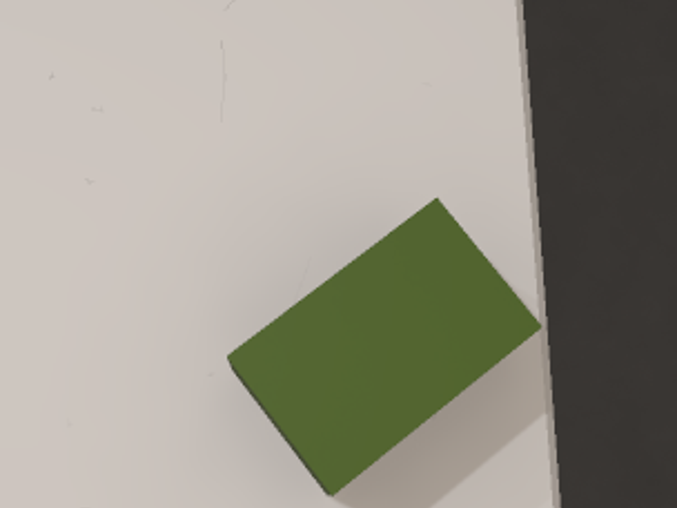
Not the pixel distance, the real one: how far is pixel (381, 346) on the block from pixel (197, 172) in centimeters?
5.7
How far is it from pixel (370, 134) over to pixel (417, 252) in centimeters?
3.9
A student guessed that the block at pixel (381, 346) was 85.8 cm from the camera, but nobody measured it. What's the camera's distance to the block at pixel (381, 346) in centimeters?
18.9
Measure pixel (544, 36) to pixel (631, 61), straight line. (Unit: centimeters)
8.1
